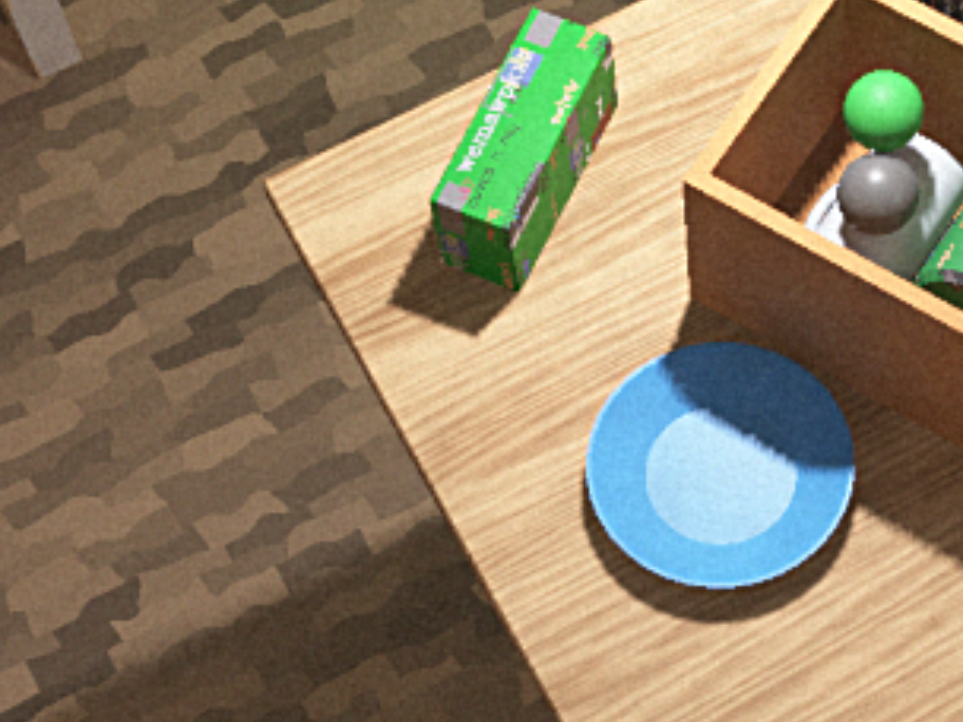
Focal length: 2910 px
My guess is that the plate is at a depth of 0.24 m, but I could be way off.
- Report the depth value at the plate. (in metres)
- 2.04 m
